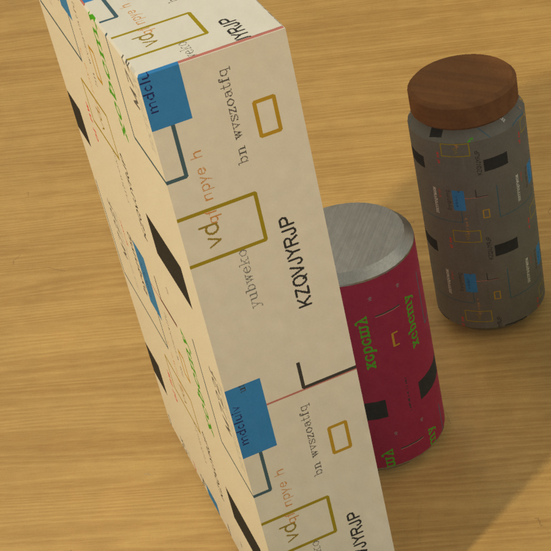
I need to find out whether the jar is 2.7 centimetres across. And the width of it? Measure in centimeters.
5.9 centimetres
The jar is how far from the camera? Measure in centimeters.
76.4 centimetres
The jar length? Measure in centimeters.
15 centimetres
